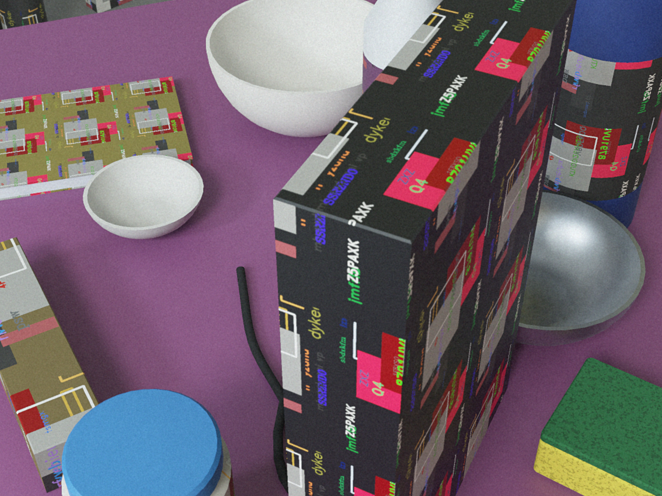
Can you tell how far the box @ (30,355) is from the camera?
Approx. 622 mm
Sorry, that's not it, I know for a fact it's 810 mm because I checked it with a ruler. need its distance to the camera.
810 mm
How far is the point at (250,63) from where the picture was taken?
Approx. 1163 mm
